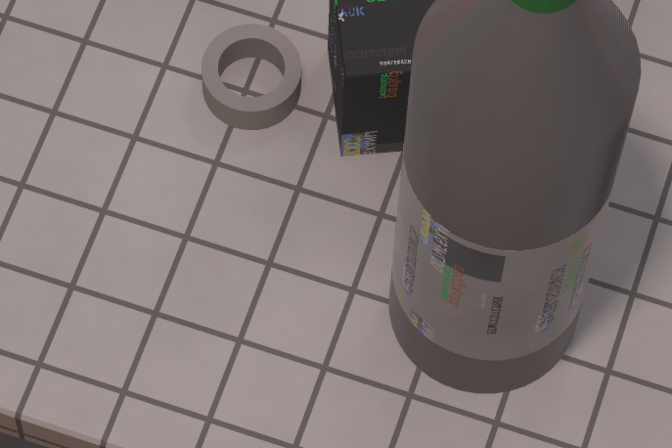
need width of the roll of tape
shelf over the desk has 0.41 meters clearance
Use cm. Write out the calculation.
Depth ≈ 123.8 cm
Opposite edges: (201, 76), (300, 76)
Size in pixels = 300 - 201 = 99 px
Focal length ≈ 2610 px
Actual size = depth * size in pixels / focal length = 123.8 * 99 / 2610 = 4.7 cm
